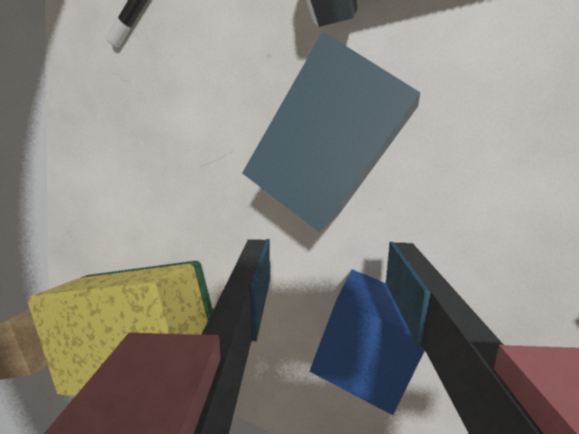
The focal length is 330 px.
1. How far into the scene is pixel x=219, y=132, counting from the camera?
17.4 cm
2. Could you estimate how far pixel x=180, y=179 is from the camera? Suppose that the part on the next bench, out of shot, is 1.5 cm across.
18.8 cm
